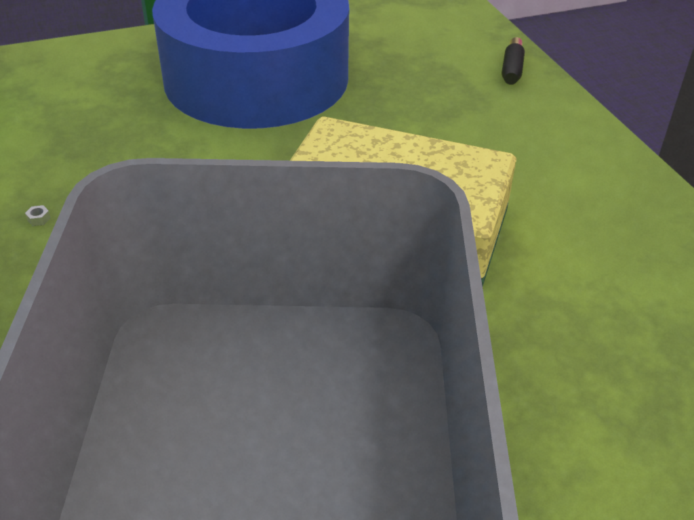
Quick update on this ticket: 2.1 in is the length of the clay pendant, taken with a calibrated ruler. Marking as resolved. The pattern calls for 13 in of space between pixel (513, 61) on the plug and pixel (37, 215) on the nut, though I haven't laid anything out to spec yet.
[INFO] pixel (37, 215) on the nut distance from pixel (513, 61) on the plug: 11.5 in
